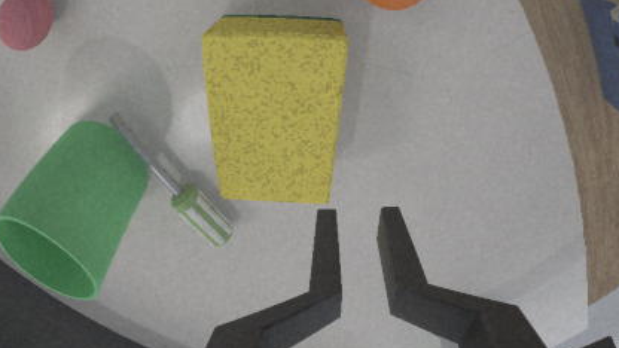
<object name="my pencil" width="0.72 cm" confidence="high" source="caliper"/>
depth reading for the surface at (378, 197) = 27 cm
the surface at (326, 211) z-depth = 8 cm
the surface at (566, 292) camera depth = 42 cm
